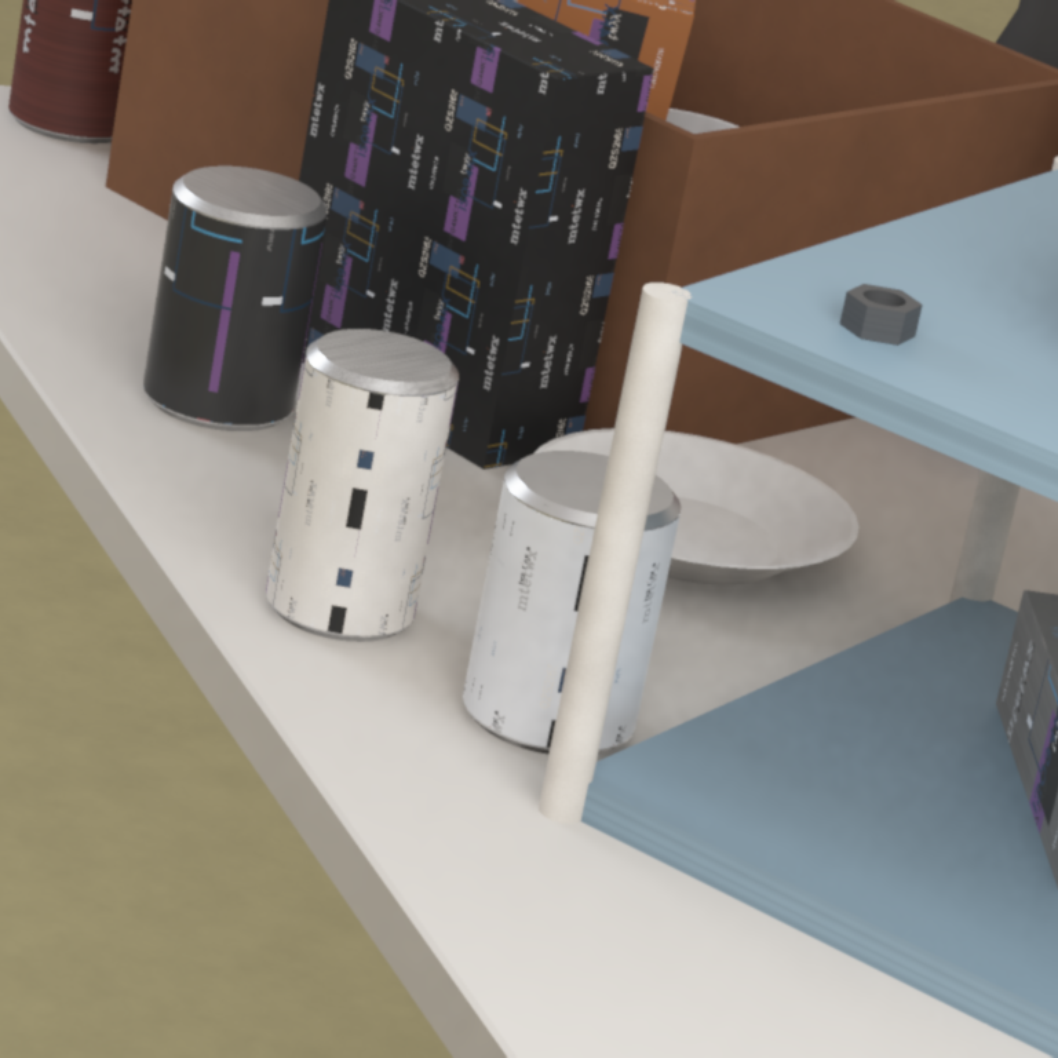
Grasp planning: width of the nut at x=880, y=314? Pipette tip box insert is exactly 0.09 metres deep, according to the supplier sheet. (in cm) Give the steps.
Distance from the camera: about 165.1 cm
Edge pixels: (843, 307), (918, 321)
Apparent size = sqrt((918 - 843)^2 + (321 - 307)^2) = 76 px
Focal length: about 4330 px
Actual size = distance from the camera * apparent size / focal length = 165.1 * 76 / 4330 = 2.9 cm
